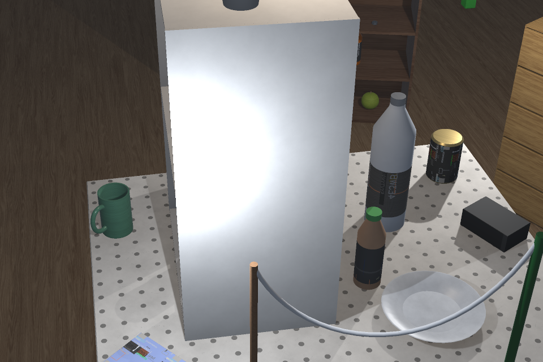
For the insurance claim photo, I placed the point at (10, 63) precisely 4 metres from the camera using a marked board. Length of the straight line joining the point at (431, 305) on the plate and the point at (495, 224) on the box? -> 0.27 metres
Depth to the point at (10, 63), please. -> 4 metres
